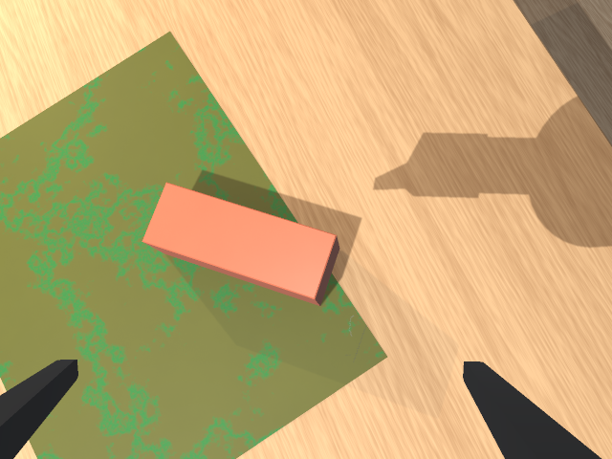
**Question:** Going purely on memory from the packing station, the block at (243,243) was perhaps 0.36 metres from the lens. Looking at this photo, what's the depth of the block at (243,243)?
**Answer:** 0.34 metres

